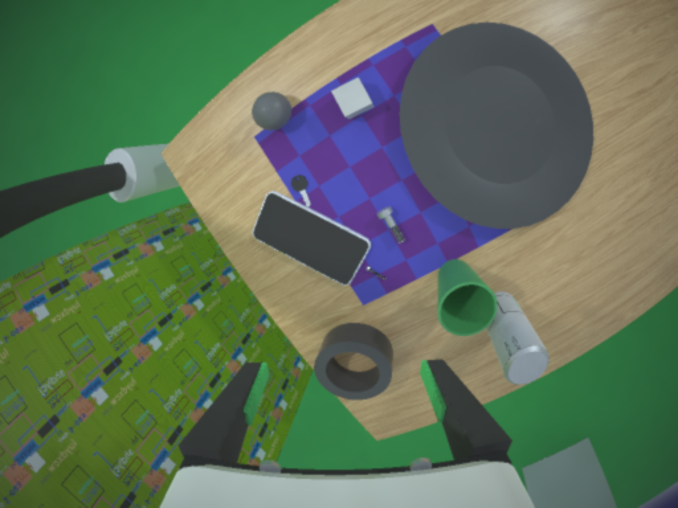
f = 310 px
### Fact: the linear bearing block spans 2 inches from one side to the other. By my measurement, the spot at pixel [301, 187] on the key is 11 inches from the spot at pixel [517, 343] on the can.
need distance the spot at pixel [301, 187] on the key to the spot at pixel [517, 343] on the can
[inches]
11 inches

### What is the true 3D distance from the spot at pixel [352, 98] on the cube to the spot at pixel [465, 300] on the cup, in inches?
~9.7 inches

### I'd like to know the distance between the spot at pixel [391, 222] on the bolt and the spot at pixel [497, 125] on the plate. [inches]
~6.3 inches

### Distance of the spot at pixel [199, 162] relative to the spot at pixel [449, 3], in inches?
~14 inches

